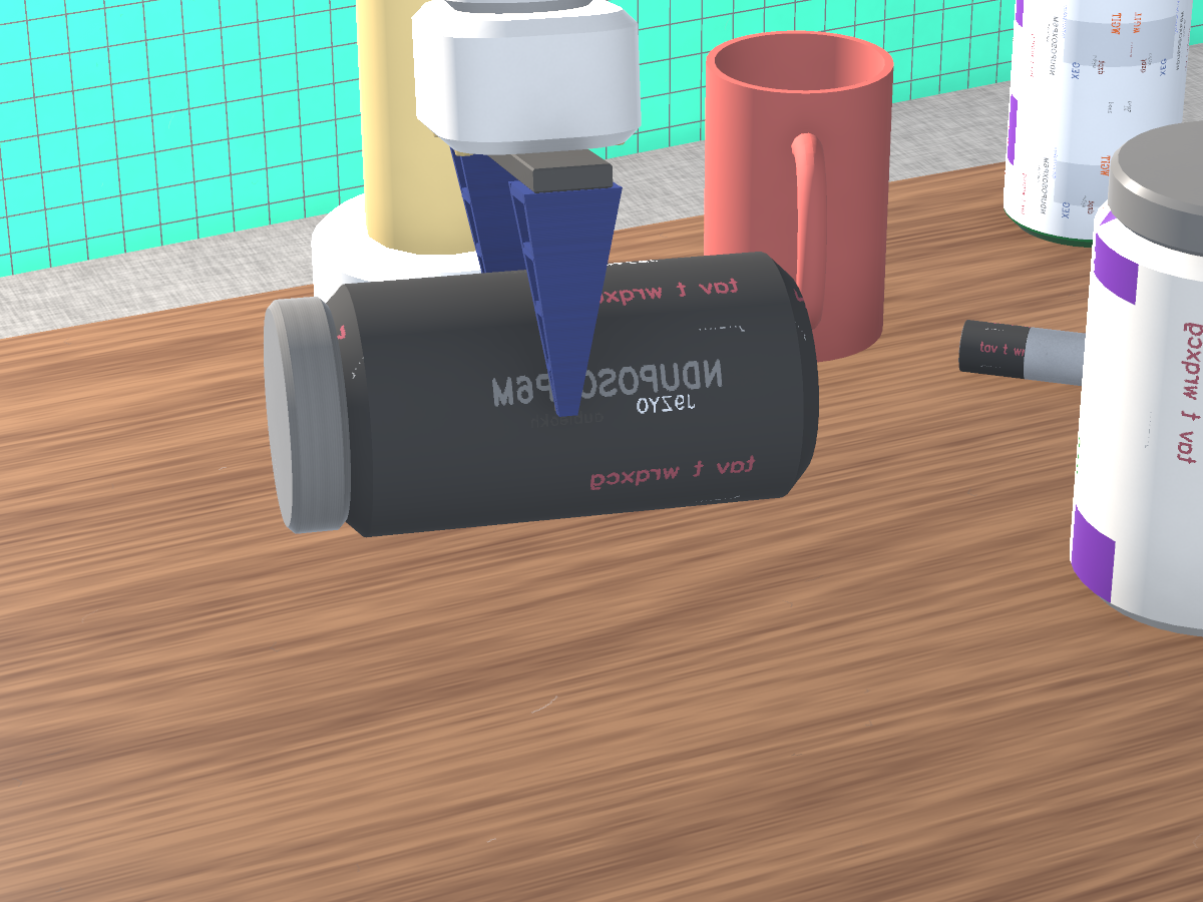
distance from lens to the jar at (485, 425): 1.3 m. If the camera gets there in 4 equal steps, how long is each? 0.325 m
